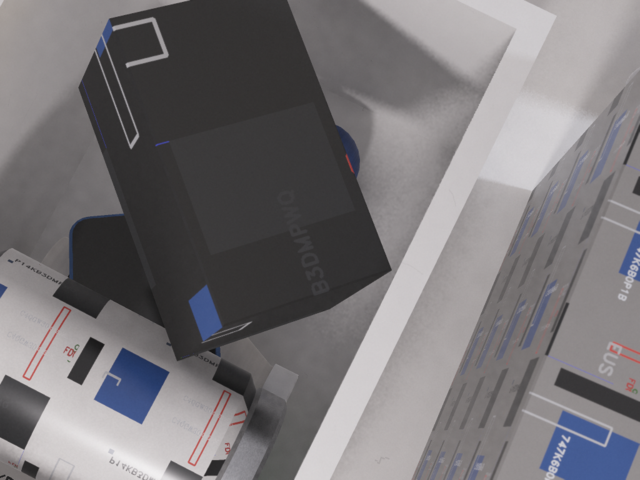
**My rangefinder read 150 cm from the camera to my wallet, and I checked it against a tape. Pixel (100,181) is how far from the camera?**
70.9 cm.

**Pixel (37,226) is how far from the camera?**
69 cm.

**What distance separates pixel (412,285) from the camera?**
48.3 cm.

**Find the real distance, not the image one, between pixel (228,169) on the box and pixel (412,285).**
8 cm.

